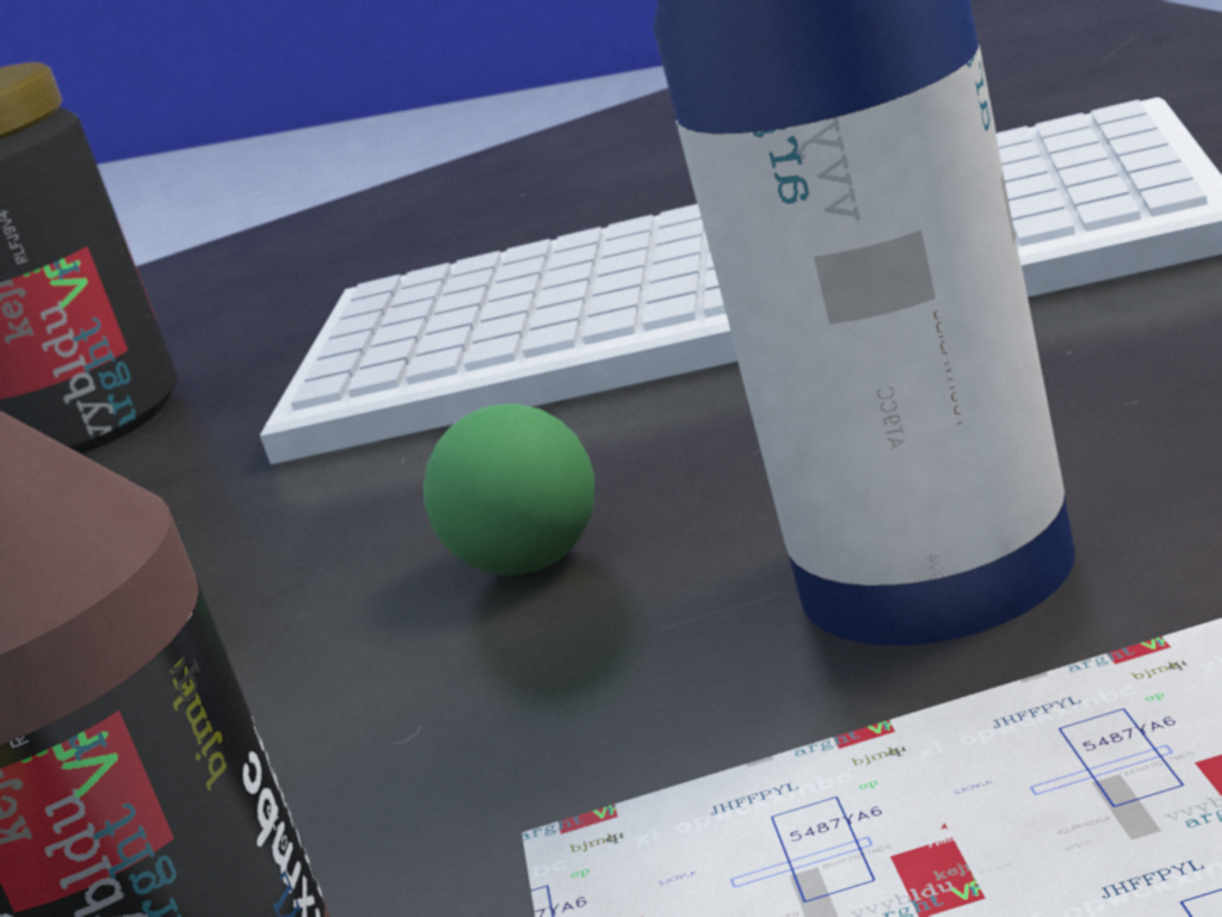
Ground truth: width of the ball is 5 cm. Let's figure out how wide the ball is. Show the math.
Real size ≈ 5.0 cm, as given
So the width is 5.0 cm.
